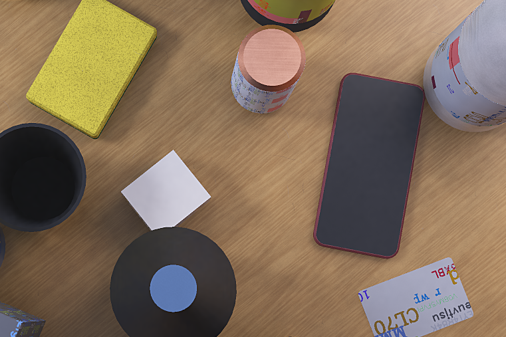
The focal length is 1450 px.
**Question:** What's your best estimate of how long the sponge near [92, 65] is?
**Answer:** Approx. 0.11 m.

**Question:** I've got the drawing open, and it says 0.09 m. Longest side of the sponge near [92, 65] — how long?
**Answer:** 0.09 m.

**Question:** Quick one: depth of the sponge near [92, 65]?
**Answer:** Approx. 1.03 m.

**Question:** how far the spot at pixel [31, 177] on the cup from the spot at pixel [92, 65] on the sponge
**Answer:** Approx. 0.09 m.

